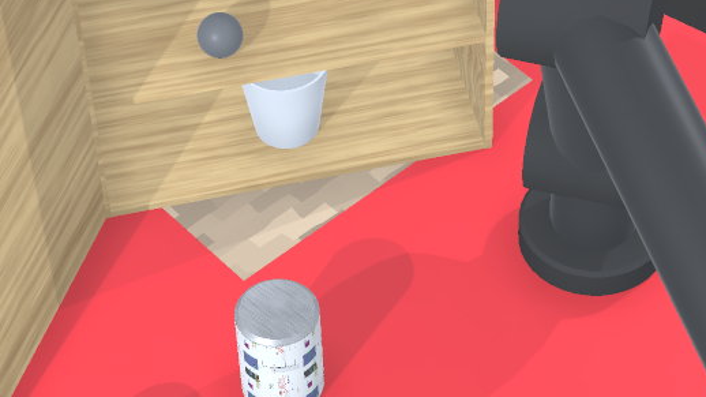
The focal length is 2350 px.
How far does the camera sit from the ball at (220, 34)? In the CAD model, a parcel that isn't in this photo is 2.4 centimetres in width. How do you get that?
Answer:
Real size ≈ 4.1 cm
Endpoints: (204, 19), (235, 51)
Size in pixels = √((235 − 204)² + (51 − 19)²) = 45 px
Depth = focal length × real size ÷ size in pixels = 2350 × 4.1 ÷ 45 = 214.1 cm
